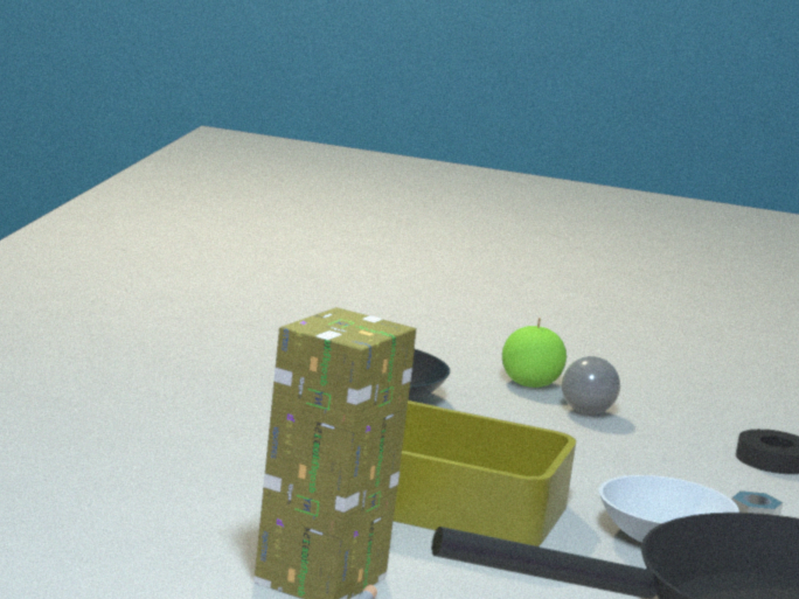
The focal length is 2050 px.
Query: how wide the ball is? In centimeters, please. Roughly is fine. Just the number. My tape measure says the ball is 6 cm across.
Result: 6
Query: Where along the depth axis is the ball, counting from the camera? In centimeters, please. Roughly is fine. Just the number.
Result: 215
